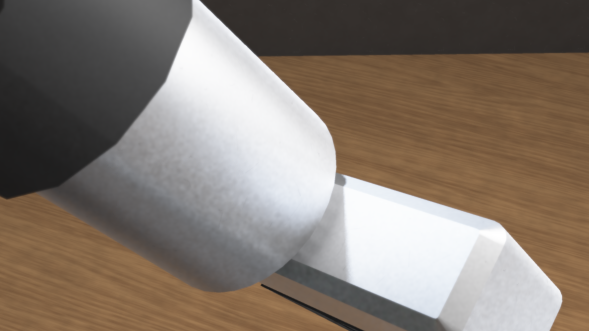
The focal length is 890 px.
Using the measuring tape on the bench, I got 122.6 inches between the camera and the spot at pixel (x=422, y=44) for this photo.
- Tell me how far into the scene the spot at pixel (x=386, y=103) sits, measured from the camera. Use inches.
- 114.3 inches
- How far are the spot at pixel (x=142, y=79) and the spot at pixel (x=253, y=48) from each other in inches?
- 116.1 inches
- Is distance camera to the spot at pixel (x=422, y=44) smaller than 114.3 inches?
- No
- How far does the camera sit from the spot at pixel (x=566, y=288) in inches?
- 89.8 inches
